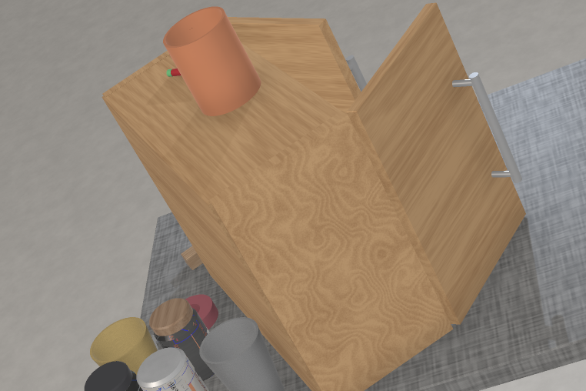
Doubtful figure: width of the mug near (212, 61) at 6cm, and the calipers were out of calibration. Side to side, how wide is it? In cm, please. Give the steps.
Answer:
Depth ≈ 153.0 cm
Edges: (183, 78), (242, 45)
Apparent span = √((242 - 183)² + (78 - 45)²) = 68 px
Focal length ≈ 1340 px
True span = depth · apparent span / focal length = 153.0 · 68 / 1340 = 7.8 cm
